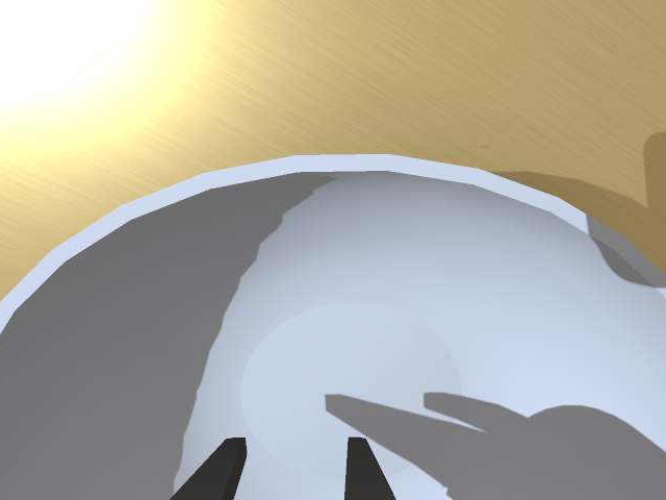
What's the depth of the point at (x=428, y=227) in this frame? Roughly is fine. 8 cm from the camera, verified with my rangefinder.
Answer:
8 cm
